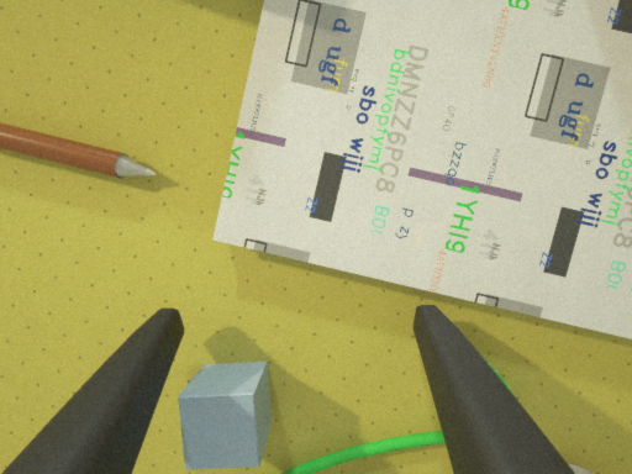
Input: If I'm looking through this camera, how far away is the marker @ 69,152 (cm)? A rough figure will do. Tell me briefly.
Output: Relative to the camera, the marker @ 69,152 sits at a depth of 15 cm.
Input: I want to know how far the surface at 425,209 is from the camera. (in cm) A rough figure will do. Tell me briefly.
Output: The distance between the lens and the surface at 425,209 is 15 cm.
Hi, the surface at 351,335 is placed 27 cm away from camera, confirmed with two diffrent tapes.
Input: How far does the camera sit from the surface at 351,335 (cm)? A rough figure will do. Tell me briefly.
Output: The z-distance from the camera to the surface at 351,335 is 27 cm.
